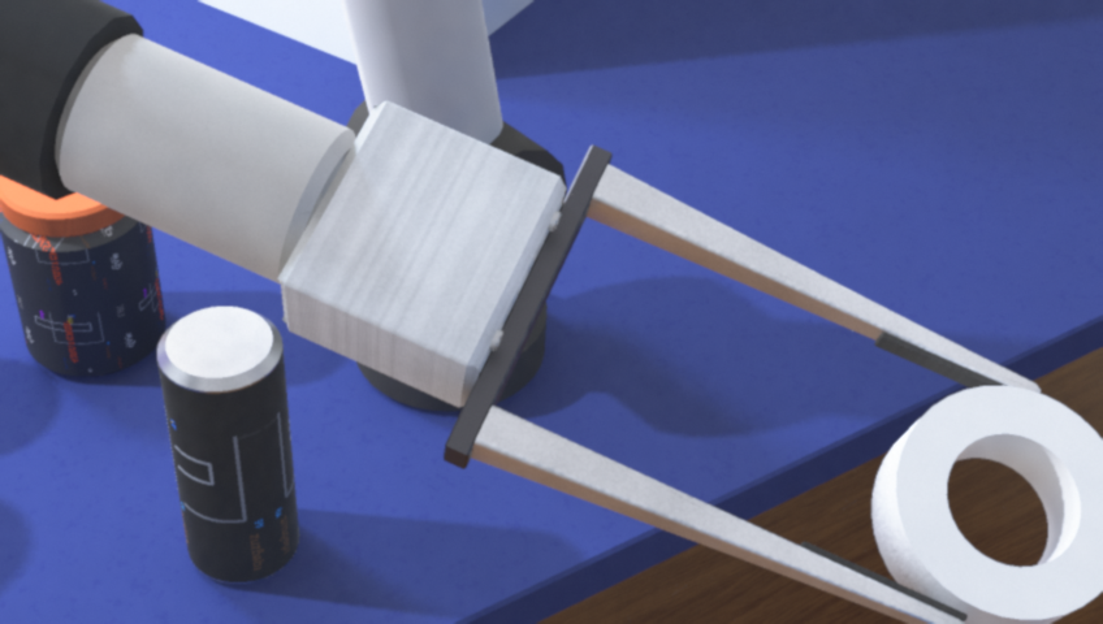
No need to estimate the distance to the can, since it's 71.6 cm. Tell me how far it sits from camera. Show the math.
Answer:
Depth: about 71.6 cm (from the question)
Answer: 71.6 cm
